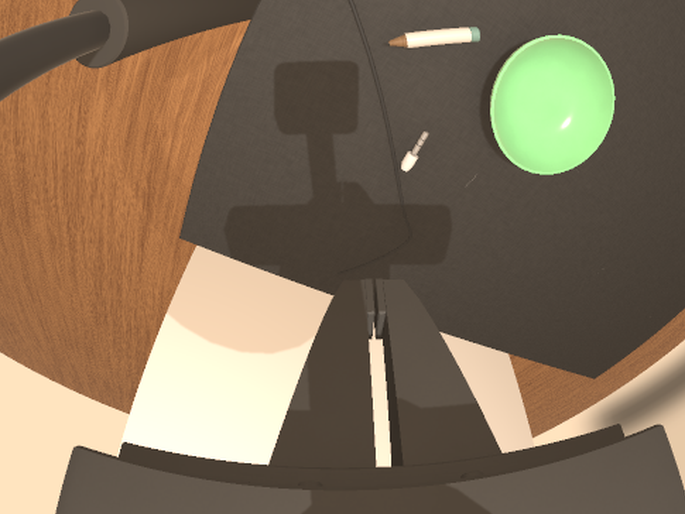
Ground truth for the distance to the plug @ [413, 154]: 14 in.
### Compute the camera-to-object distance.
The range from the camera to the plug @ [413, 154] is 14 in.

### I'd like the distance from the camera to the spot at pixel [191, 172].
The depth of the spot at pixel [191, 172] is 53.1 in.

